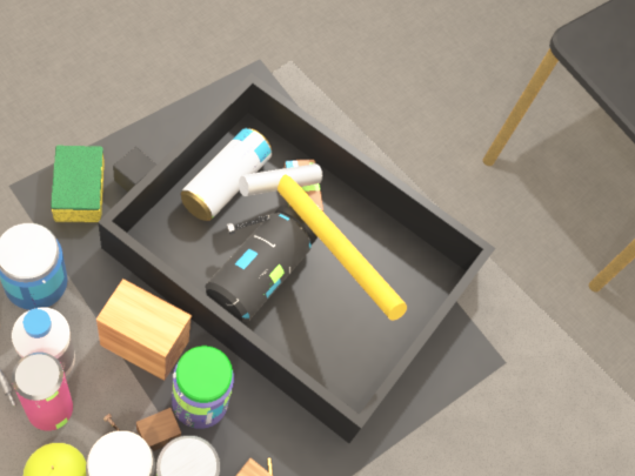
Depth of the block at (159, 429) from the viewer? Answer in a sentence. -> The camera is 42.4 in from the block at (159, 429).
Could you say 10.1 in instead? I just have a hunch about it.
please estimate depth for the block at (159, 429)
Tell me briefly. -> Somewhere near 42.4 in.
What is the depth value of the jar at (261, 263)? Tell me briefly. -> Around 45 in.
